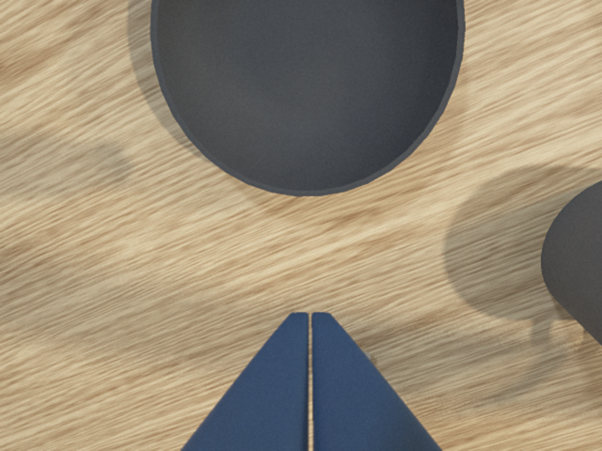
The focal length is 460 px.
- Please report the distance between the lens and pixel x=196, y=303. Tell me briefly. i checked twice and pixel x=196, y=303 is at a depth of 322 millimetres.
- The distance from the camera to pixel x=196, y=303 is 322 millimetres.
